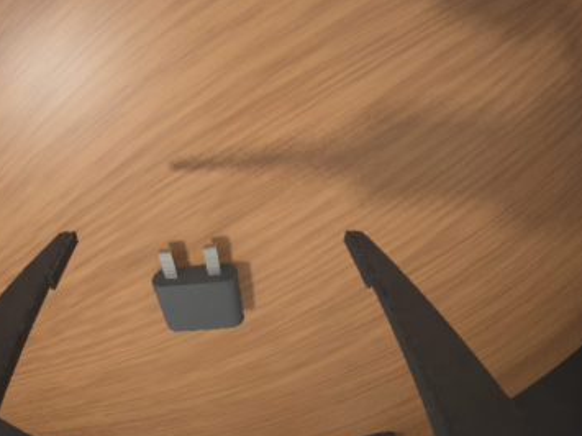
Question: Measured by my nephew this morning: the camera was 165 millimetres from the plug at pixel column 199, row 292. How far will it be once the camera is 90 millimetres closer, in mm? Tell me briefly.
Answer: That comes to 75 millimetres.

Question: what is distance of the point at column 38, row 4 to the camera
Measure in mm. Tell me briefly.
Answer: 90 millimetres from the camera.

